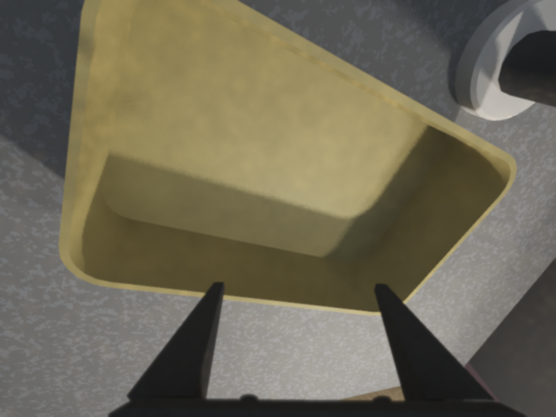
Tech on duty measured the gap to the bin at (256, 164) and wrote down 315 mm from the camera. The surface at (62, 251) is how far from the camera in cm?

21.5 centimetres.

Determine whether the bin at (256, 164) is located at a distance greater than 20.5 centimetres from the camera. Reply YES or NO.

YES.

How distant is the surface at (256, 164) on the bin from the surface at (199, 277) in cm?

13.6 centimetres.

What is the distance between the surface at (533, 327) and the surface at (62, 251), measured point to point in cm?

97.8 centimetres.

